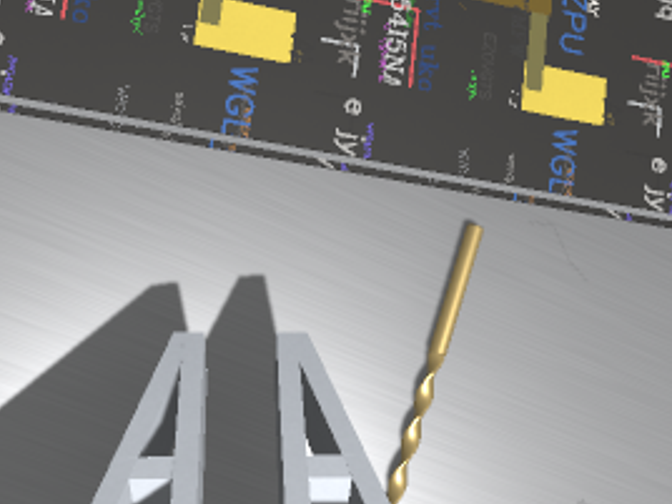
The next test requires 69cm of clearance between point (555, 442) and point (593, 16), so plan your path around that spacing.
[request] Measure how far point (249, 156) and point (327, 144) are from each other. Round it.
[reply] 2cm.
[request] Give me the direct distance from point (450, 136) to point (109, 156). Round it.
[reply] 6cm.
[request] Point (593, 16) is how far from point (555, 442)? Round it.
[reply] 9cm.
